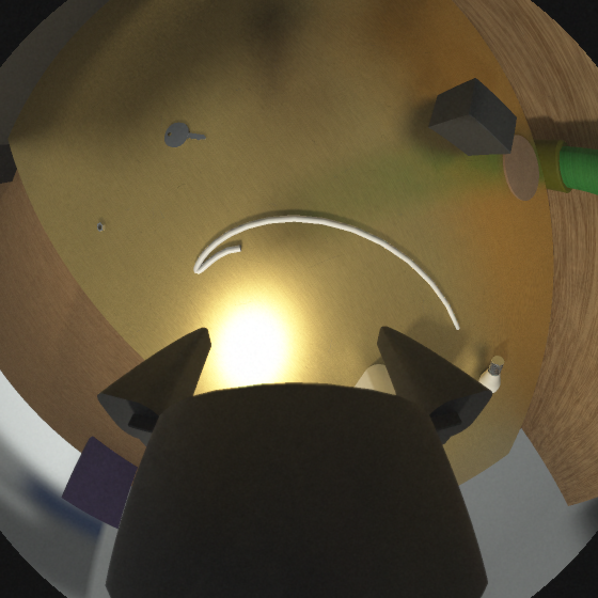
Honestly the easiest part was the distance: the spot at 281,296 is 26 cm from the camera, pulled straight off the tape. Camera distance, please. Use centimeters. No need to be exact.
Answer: 26
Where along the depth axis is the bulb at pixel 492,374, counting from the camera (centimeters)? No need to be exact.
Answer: 32
